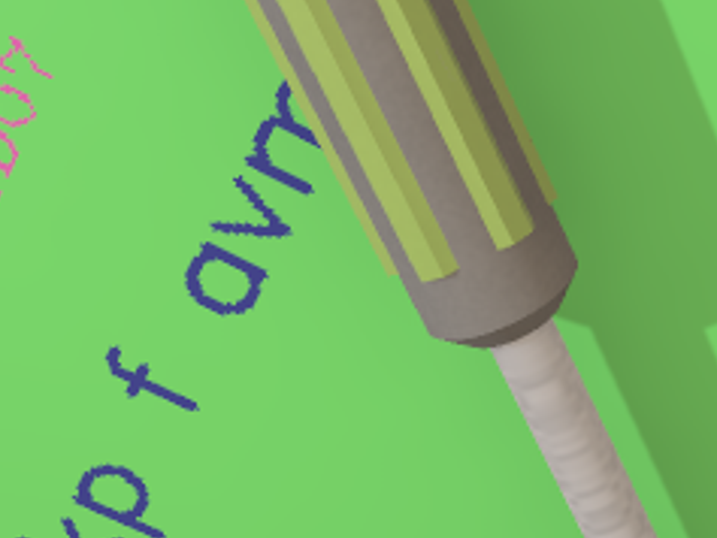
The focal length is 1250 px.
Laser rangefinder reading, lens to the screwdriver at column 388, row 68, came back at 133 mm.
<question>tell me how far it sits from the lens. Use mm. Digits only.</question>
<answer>133</answer>
